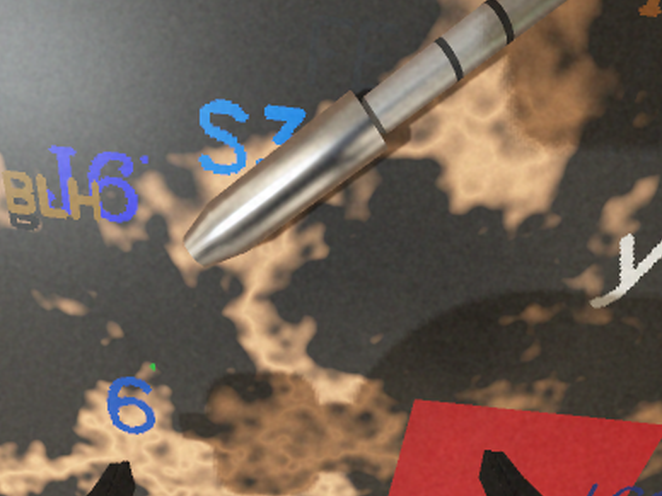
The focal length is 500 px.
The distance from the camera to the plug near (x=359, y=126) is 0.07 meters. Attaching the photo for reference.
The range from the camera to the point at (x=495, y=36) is 0.07 meters.
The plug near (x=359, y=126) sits 0.07 meters from the camera.
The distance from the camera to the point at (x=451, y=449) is 0.1 meters.
